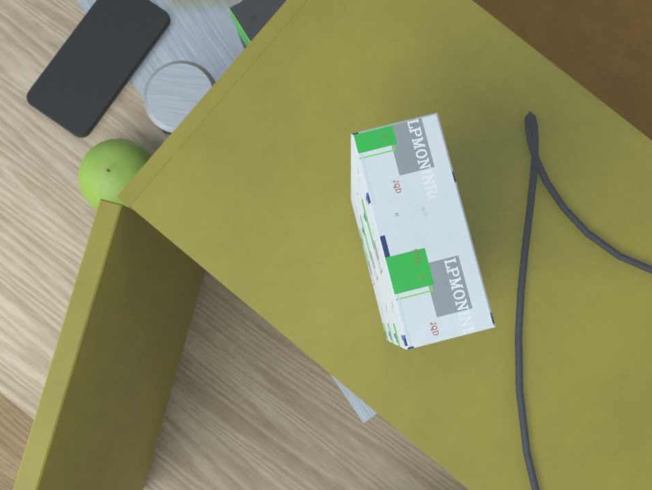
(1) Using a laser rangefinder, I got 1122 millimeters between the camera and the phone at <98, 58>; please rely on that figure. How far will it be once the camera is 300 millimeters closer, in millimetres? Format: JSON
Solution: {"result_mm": 822}
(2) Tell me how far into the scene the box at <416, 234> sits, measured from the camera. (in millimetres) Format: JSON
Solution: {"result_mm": 426}
